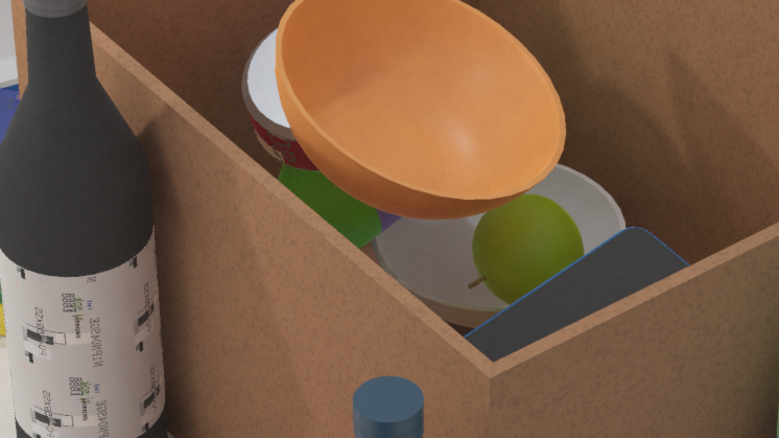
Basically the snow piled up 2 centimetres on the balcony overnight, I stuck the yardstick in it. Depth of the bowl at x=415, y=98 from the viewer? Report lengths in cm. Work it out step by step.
True size: about 15.1 cm
Edge pixels: (277, 34), (550, 171)
Size in pixels = sqrt((550 - 277)^2 + (171 - 34)^2) = 305 px
Focal length: about 3440 px
Distance = focal length * true size / size in pixels = 3440 * 15.1 / 305 = 170.3 cm
